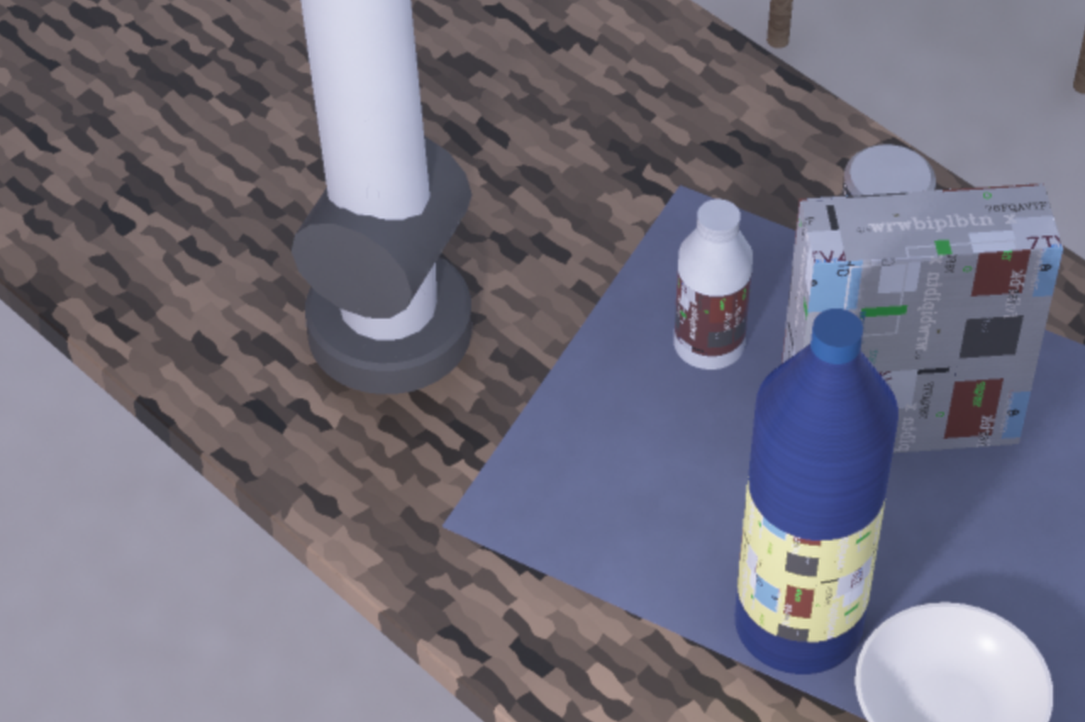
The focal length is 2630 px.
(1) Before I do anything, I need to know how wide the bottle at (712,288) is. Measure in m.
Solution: For the bottle at (712,288), the width is 0.05 m.
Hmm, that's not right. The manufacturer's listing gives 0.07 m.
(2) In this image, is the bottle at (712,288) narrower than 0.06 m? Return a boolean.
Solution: False
